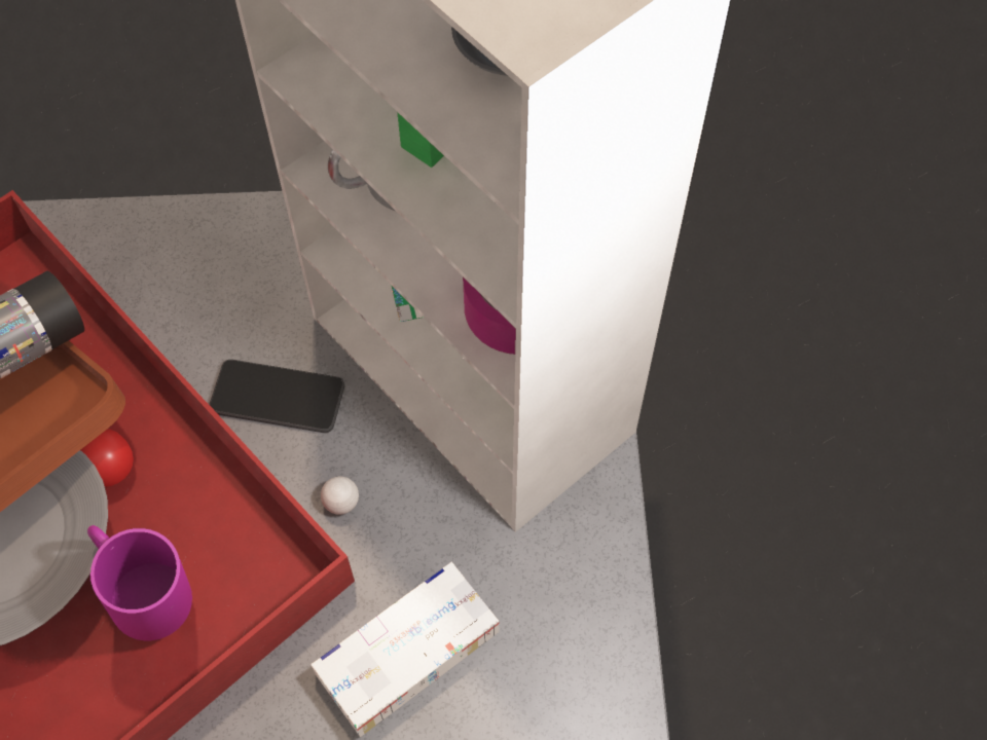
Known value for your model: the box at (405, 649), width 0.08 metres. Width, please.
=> 0.08 metres
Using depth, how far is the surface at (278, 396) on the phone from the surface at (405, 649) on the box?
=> It comes to 0.32 metres.
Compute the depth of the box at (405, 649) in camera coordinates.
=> The depth is 1.22 metres.
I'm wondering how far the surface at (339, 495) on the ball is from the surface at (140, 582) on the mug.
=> Straight line: 0.21 metres.
